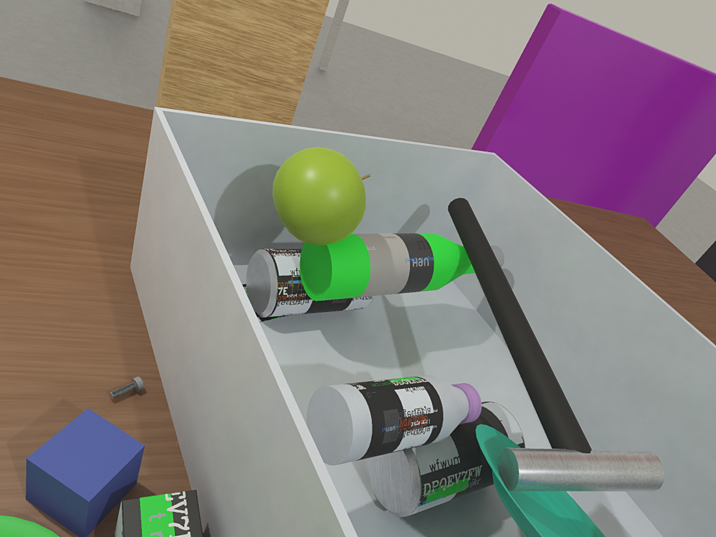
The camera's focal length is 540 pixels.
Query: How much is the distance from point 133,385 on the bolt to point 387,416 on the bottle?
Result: 209 millimetres
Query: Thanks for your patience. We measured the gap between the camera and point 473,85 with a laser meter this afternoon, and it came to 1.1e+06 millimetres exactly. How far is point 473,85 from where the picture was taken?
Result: It looks closer to 4452 millimetres, so I'd double-check that 1.1e+06 millimetres.
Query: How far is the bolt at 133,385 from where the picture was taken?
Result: 418 millimetres
